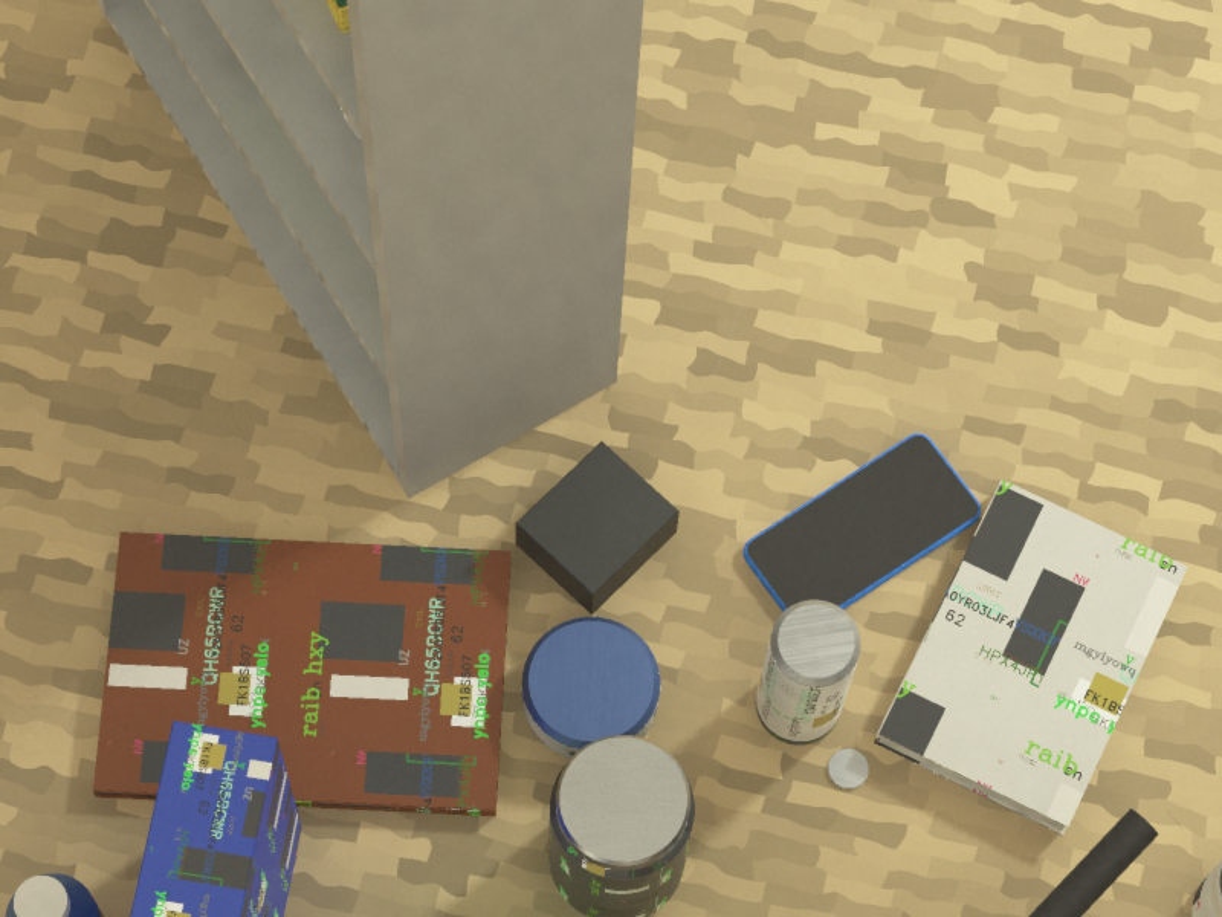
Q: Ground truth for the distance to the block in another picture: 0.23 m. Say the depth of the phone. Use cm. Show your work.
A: True size ~ 14.4 cm
Edge pixels: (769, 592), (953, 470)
Size in the image = sqrt((953 - 769)**2 + (592 - 470)**2) = 221 px
Focal length ~ 3130 px
Distance from the camera = focal length * true size / size in the image = 3130 * 14.4 / 221 = 203.9 cm
